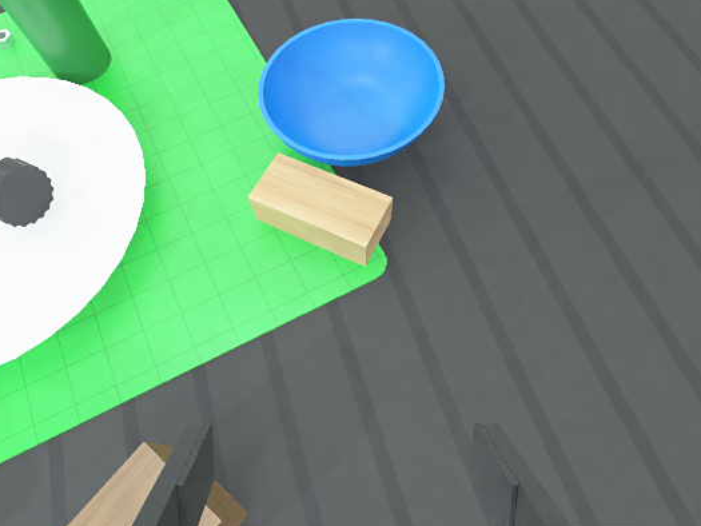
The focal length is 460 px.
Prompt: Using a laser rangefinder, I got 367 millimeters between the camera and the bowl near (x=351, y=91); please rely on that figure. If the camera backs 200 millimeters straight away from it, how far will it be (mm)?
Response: 567 millimeters

